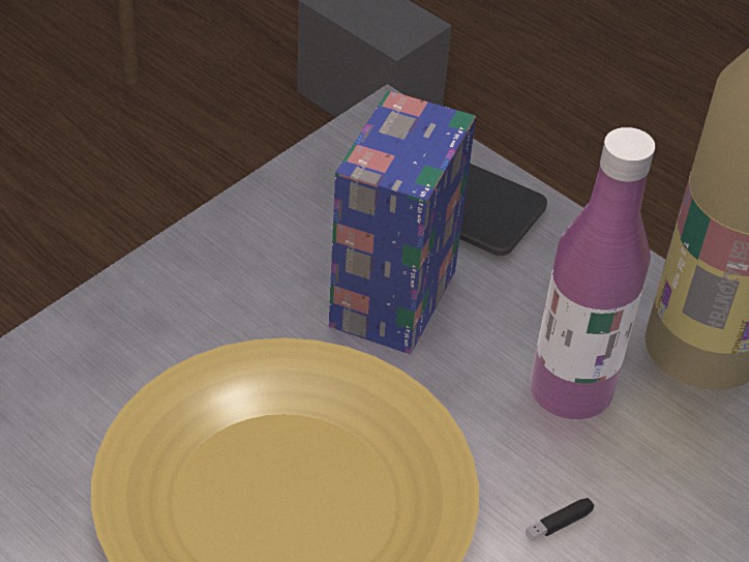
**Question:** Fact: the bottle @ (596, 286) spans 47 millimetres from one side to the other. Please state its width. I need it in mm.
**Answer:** 47 millimetres.

